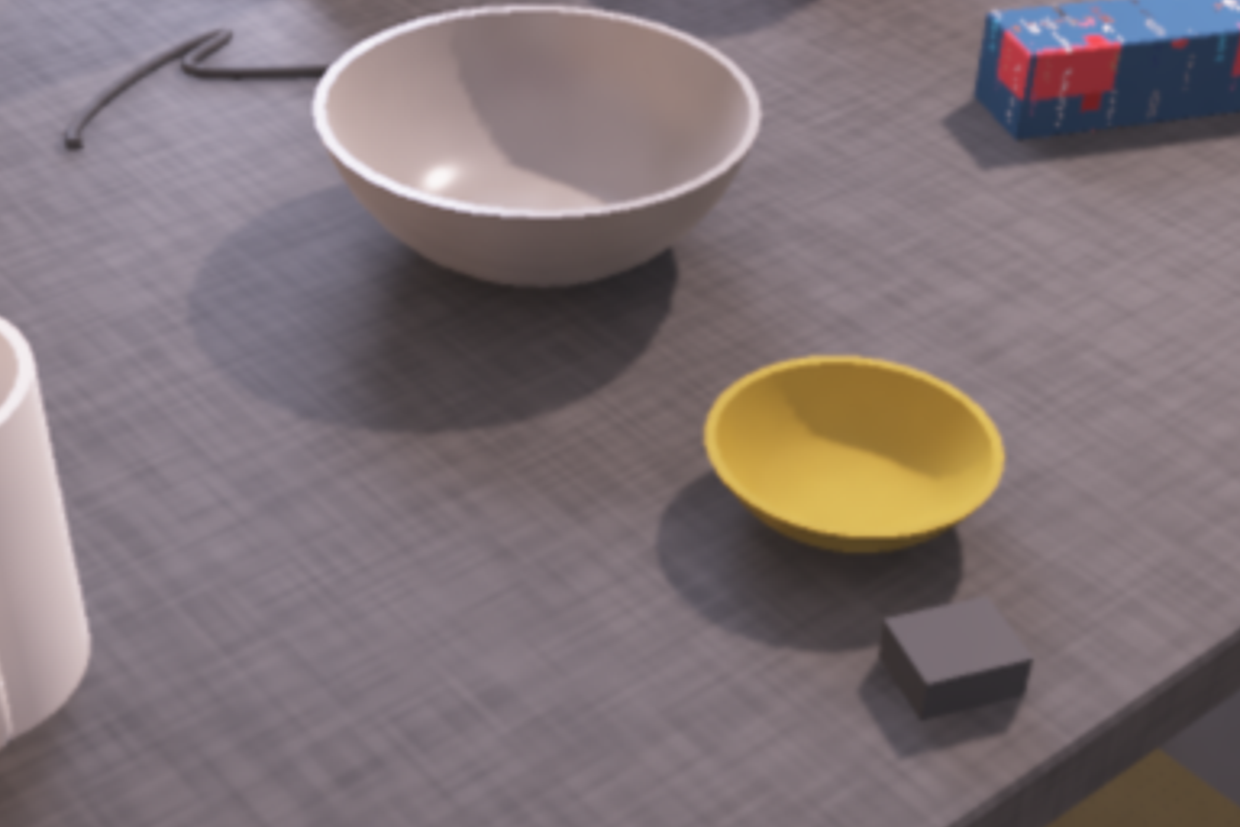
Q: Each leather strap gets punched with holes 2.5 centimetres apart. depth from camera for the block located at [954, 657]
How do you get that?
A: Real size ≈ 3.5 cm
Opposite edges: (890, 673), (1019, 642)
Size in the image = √((1019 - 890)² + (673 - 642)²) = 133 px
Focal length ≈ 1930 px
Depth = focal length · real size / size in the image = 1930 · 3.5 / 133 = 50.8 cm
